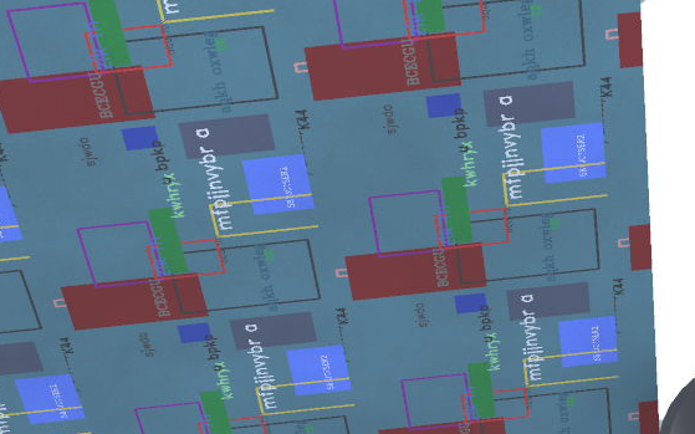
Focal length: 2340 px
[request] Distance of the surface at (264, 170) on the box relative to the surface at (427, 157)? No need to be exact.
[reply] Approximately 4 cm.
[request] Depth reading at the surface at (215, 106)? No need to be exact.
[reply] Approximately 60 cm.
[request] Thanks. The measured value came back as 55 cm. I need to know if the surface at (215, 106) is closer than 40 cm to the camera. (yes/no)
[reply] No.
